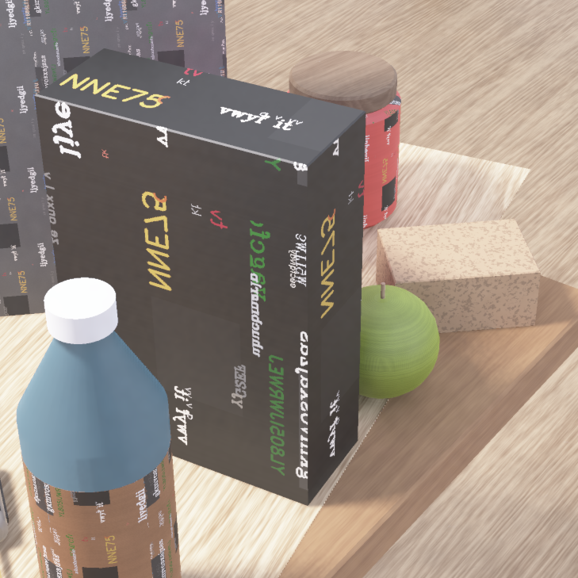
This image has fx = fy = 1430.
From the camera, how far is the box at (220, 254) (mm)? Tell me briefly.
Maybe 714 millimeters.
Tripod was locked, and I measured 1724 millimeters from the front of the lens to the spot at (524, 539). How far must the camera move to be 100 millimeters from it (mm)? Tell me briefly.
That would be 1624 millimeters.
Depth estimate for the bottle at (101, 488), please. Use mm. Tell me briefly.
It's 619 millimeters away.
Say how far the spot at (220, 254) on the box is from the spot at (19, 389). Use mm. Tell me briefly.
Straight line: 215 millimeters.
